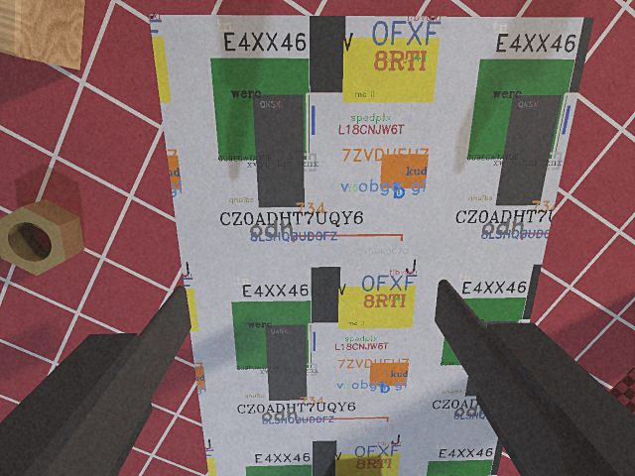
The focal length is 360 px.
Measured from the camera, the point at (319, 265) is 8 inches away.
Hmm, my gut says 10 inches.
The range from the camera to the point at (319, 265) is 8 inches.
